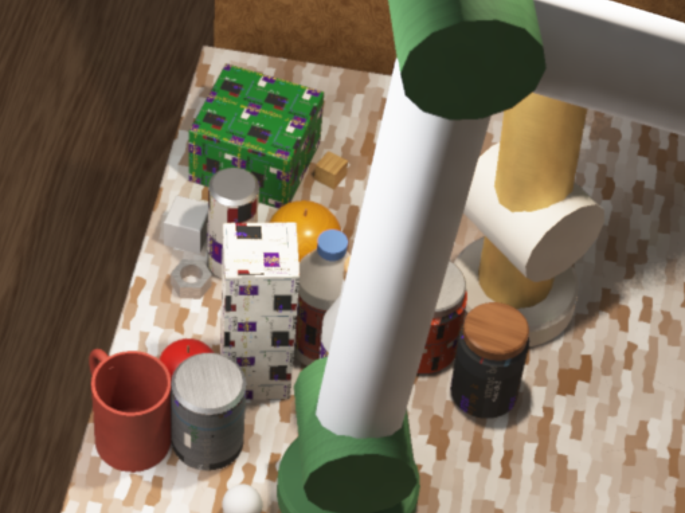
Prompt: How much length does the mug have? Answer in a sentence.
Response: The overall length of the mug works out to 0.4 feet.

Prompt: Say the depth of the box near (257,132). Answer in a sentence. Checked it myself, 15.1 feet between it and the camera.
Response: The camera sees the box near (257,132) at a depth of 15.1 feet.

